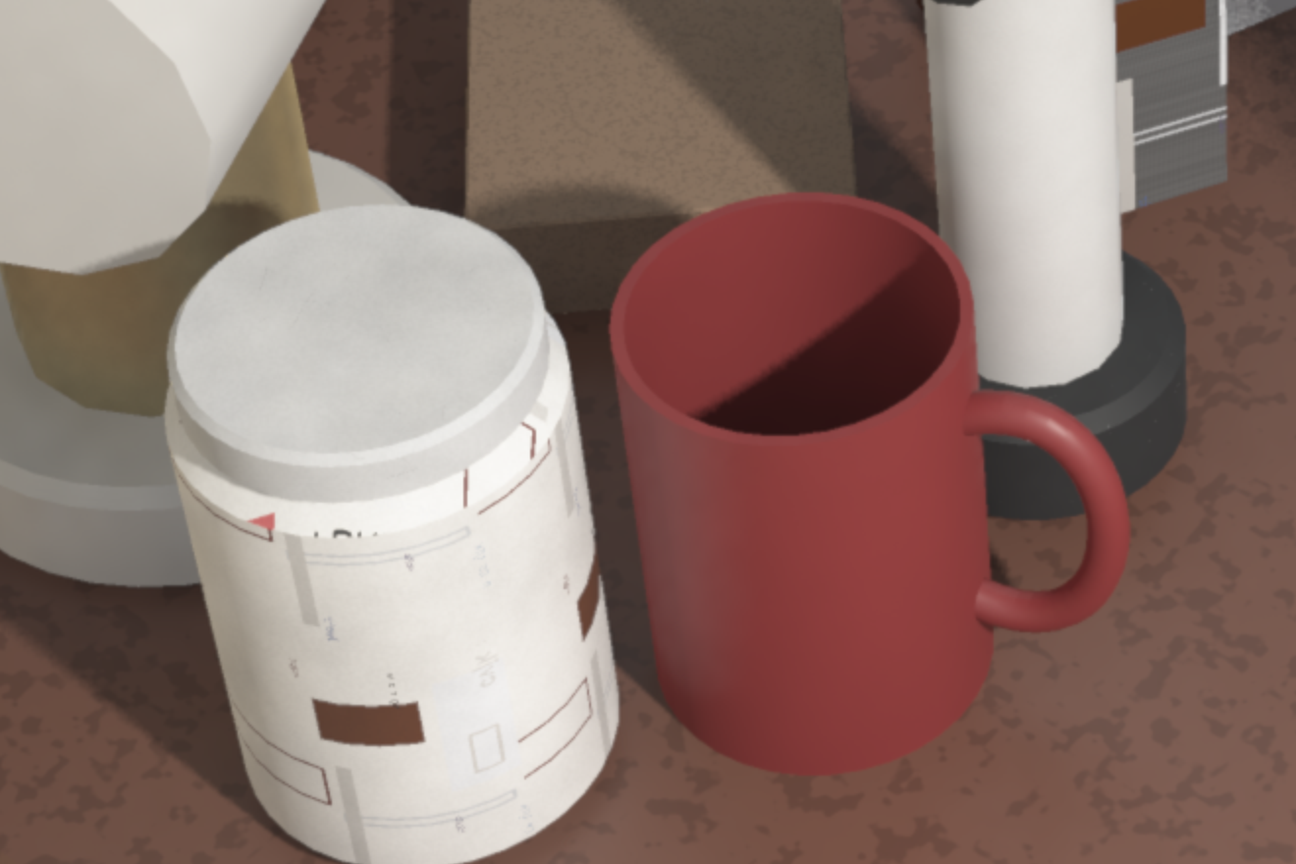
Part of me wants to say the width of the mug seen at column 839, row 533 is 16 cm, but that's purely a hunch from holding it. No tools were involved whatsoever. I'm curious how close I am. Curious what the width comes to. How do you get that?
Distance from the camera: about 101.1 cm
Endpoints: (640, 257), (976, 694)
Size in the image = sqrt((976 - 640)^2 + (694 - 257)^2) = 551 px
Focal length: about 4340 px
Real size = distance from the camera * size in the image / focal length = 101.1 * 551 / 4340 = 12.8 cm
